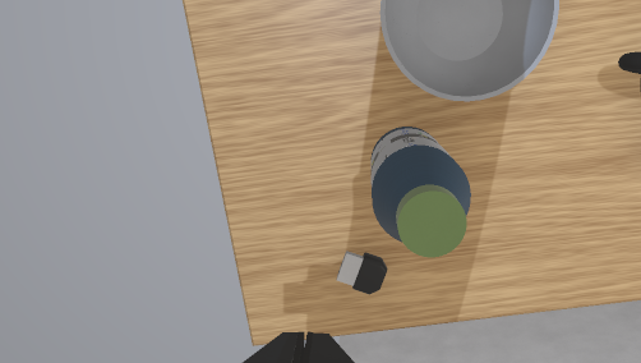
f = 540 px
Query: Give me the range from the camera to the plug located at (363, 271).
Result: roughly 38.9 cm
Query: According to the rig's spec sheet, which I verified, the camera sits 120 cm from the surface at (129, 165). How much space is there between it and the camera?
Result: 120 cm
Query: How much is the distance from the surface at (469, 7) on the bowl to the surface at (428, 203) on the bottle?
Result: roughly 18.6 cm
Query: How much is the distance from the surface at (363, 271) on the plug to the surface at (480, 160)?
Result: roughly 11.7 cm
